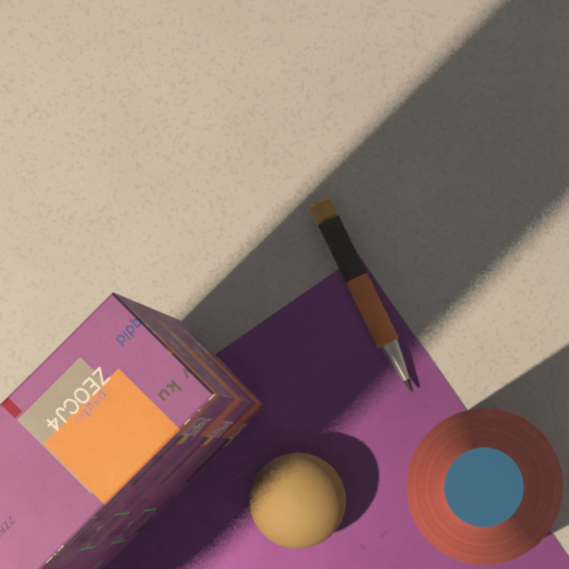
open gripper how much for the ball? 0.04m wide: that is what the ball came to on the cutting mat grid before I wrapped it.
0.04m
